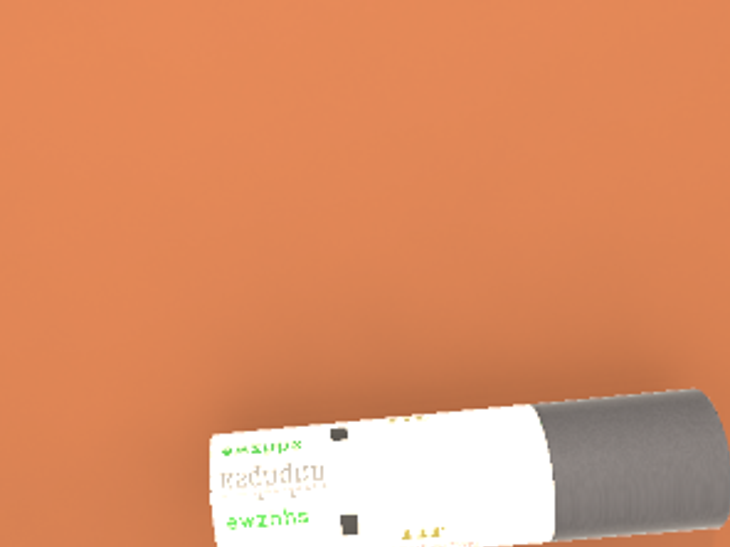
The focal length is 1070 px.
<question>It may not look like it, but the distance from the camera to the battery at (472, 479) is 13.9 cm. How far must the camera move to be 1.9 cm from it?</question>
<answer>12 cm</answer>
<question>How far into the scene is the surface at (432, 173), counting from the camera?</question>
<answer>14.2 cm</answer>
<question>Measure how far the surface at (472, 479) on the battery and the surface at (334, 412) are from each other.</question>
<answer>2.4 cm</answer>
